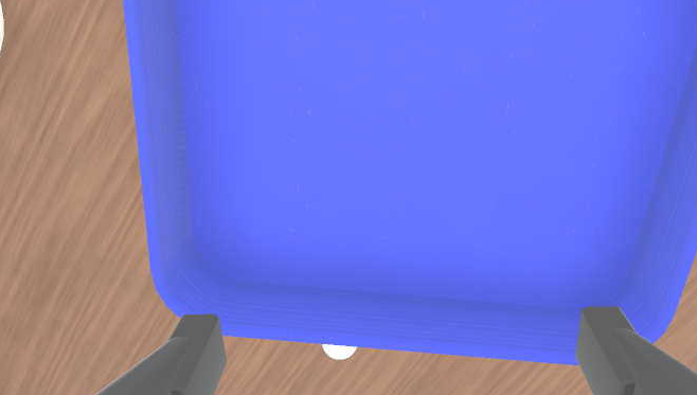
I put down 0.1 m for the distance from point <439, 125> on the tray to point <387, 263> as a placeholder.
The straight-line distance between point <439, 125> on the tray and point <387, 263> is 0.087 m.
